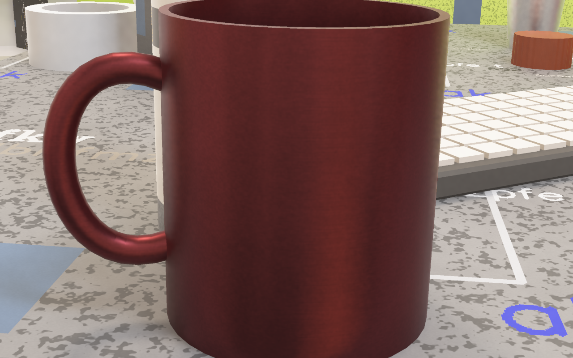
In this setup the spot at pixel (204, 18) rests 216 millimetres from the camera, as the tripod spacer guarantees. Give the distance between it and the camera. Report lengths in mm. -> 216 millimetres
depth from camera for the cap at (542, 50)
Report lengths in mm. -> 572 millimetres
